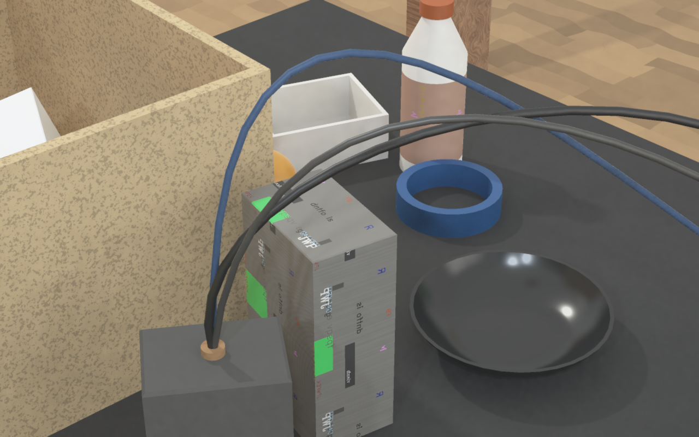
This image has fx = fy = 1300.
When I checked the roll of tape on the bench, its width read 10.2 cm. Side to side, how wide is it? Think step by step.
Actual span = 10.2 cm (given)
There's nothing to calculate: the width is 10.2 cm.
